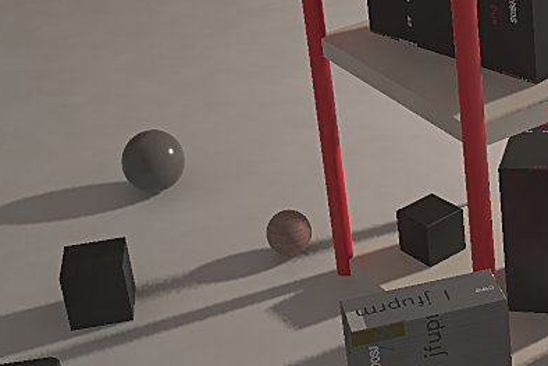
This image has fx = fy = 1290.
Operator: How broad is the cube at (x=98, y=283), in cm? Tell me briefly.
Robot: The span of the cube at (x=98, y=283) from edge to edge is 5.6 centimeters.
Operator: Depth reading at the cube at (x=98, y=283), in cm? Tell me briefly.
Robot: The cube at (x=98, y=283) has a depth from the camera of 104.1 centimeters.
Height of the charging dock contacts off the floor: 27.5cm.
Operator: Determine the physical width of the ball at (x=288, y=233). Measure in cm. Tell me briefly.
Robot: The span of the ball at (x=288, y=233) from edge to edge is 3.8 centimeters.
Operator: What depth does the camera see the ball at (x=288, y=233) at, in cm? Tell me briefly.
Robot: The range from the camera to the ball at (x=288, y=233) is 110.9 centimeters.
